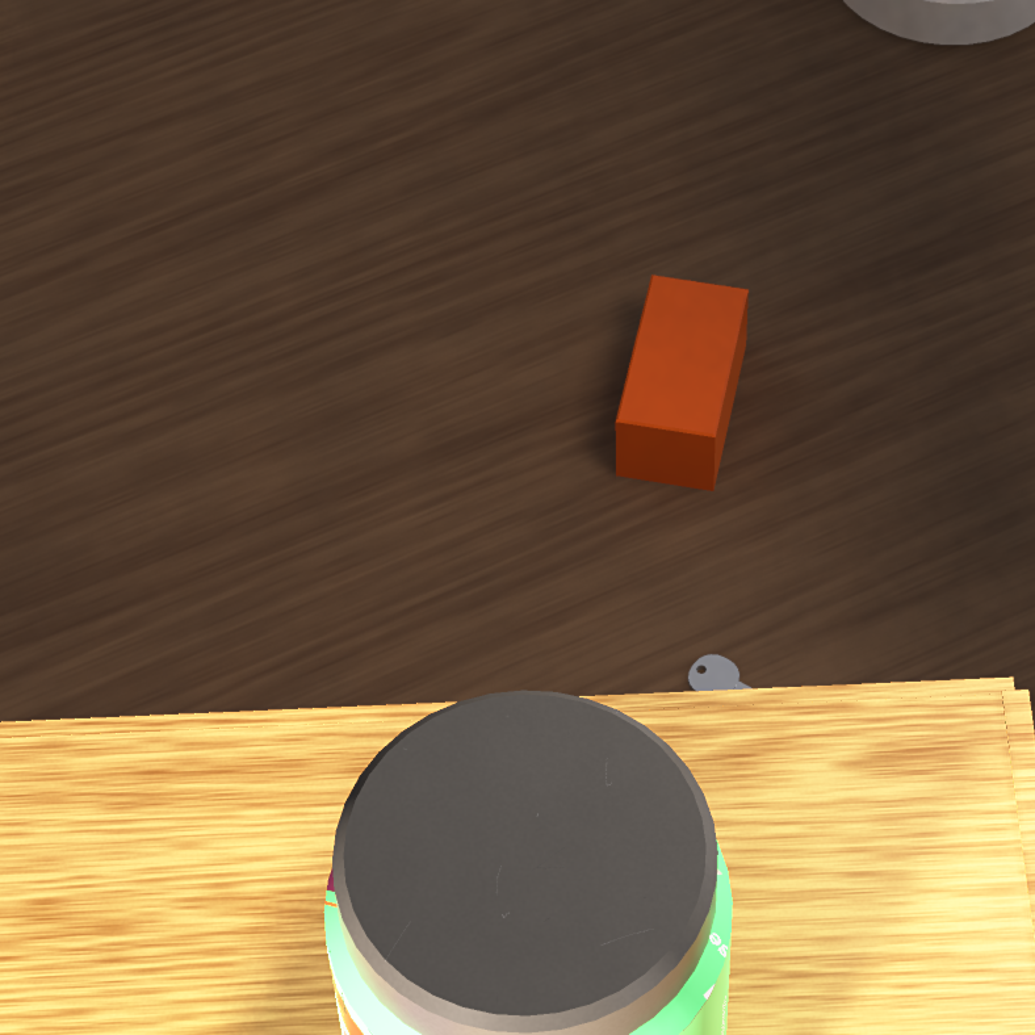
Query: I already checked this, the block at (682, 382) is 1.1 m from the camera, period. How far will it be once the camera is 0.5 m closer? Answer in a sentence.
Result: It works out to 0.6 m.
